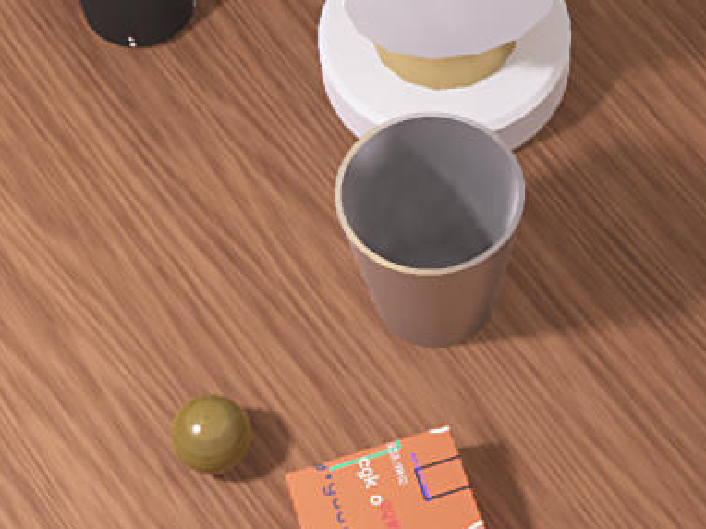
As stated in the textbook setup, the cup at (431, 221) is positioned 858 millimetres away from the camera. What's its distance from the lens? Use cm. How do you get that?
Depth ≈ 85.8 cm (from the question)
No estimate is needed, so the answer is 85.8 cm.
